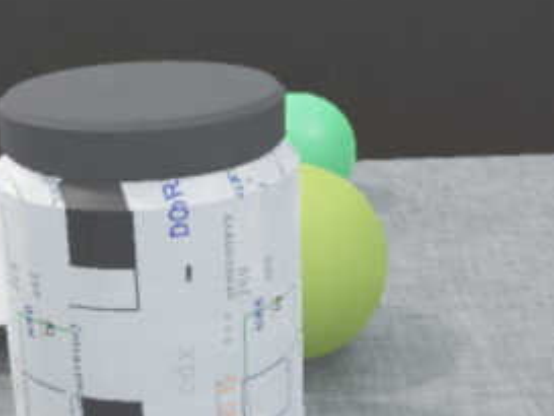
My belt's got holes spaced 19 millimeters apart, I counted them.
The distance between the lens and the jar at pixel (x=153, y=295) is 238 millimeters.
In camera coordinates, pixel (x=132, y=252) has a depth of 235 millimeters.
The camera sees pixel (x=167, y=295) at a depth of 239 millimeters.
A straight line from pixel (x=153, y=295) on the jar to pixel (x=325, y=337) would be 114 millimeters long.
